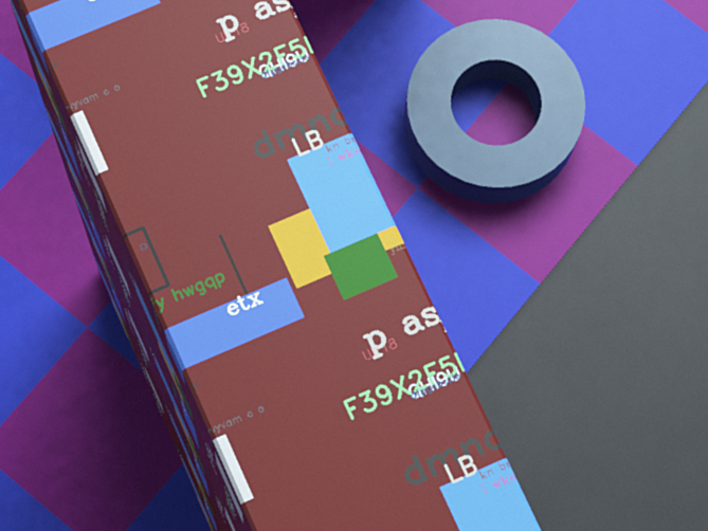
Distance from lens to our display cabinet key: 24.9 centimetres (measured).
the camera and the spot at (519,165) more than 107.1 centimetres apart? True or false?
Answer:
False
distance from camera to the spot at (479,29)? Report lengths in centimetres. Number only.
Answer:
72.1
